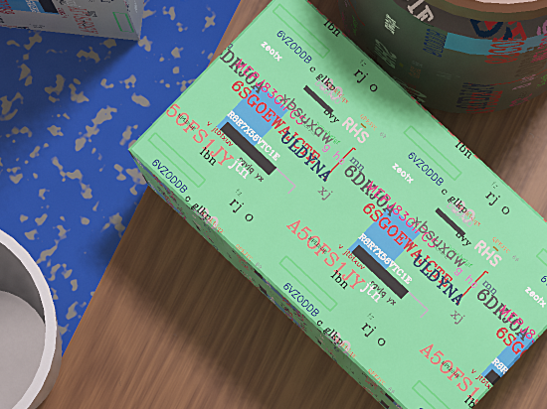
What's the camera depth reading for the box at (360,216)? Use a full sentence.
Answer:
The camera sees the box at (360,216) at a depth of 619 millimetres.
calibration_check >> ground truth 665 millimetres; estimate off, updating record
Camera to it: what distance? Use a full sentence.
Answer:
Seen from the camera, the box at (360,216) lies at a depth of 665 millimetres.
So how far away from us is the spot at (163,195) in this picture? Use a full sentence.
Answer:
The range from the camera to the spot at (163,195) is 723 millimetres.
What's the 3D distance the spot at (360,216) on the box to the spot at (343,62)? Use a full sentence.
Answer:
The distance from the spot at (360,216) on the box to the spot at (343,62) is 49 millimetres.
